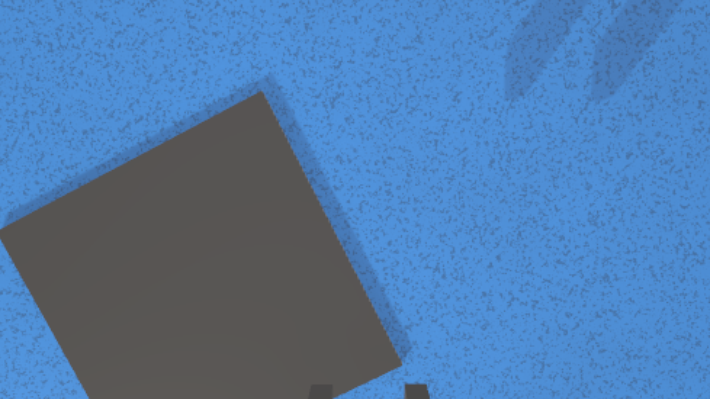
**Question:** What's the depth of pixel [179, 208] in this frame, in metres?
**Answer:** In camera coordinates, pixel [179, 208] has a depth of 0.18 m.

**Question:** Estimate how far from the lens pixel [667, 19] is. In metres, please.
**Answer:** Seen from the camera, pixel [667, 19] lies at a depth of 0.175 m.

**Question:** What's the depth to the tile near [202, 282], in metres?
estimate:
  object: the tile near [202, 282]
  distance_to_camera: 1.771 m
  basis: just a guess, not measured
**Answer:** The distance from the camera to the tile near [202, 282] is 0.182 m.

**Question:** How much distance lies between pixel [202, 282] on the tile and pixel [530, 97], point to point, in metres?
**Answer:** Going straight from pixel [202, 282] on the tile to pixel [530, 97] covers 0.115 m.

